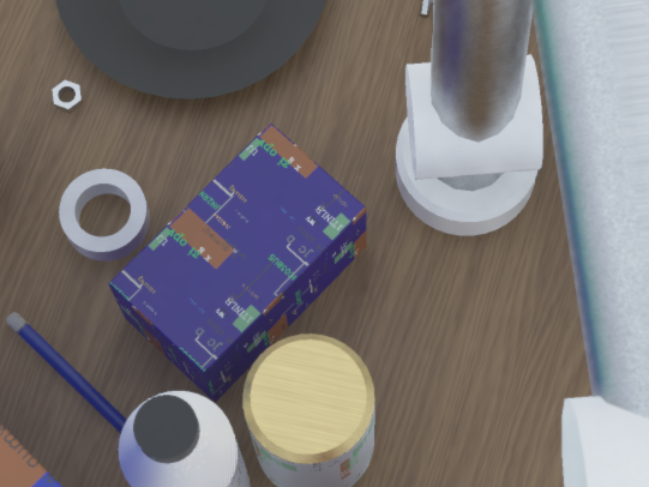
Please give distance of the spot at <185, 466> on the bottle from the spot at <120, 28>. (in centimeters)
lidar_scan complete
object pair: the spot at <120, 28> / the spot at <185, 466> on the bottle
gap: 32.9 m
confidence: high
32.9 m can't be right. It looks like about 32.9cm.
